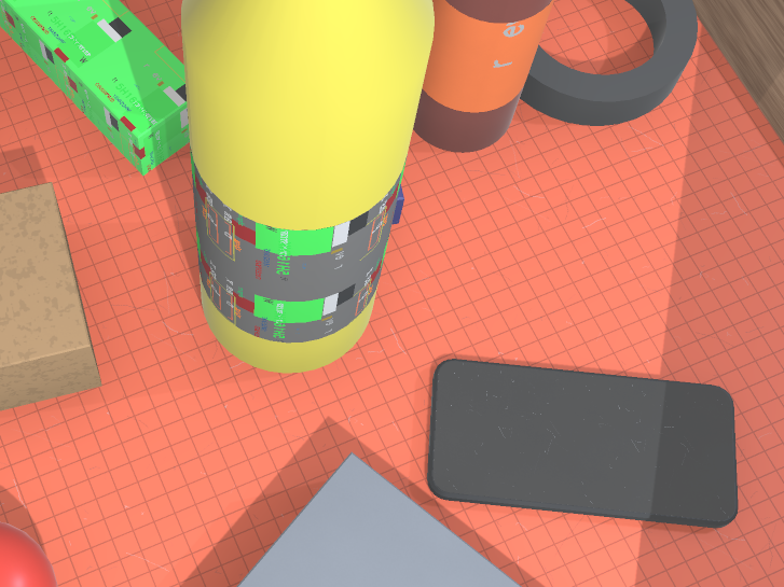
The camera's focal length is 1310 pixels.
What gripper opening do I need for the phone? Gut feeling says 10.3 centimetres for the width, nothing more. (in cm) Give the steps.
Depth ≈ 62.9 cm
Edge pixels: (578, 513), (592, 372)
Size in pixels = √((592 − 578)² + (513 − 372)²) = 142 px
True size = depth × size in pixels / focal length = 62.9 × 142 / 1310 = 6.8 cm
